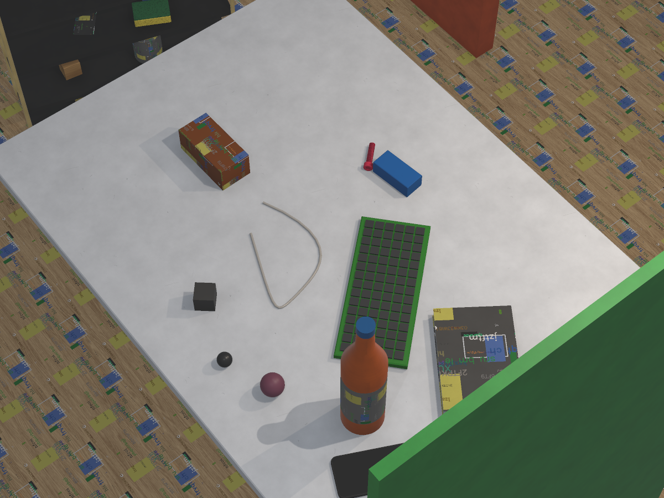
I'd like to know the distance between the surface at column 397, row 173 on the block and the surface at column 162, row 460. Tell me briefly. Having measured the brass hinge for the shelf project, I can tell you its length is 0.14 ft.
Estimated: 3 ft.

